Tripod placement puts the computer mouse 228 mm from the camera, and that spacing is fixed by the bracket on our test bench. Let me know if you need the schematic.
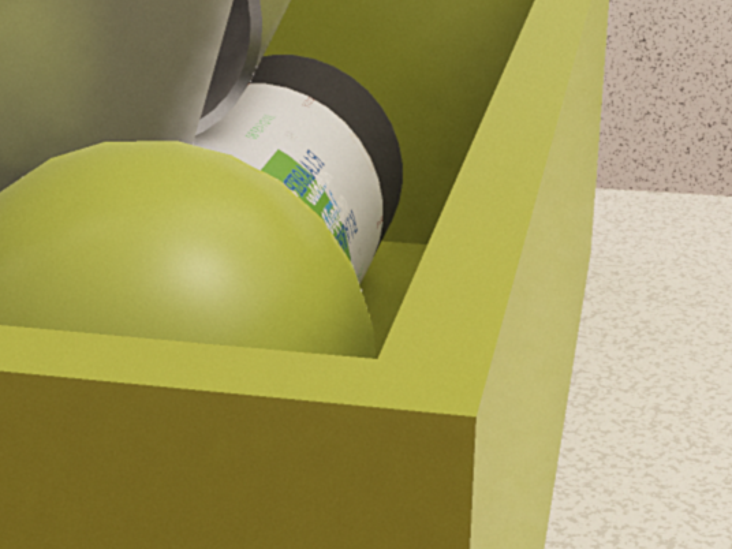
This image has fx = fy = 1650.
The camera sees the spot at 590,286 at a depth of 559 mm.
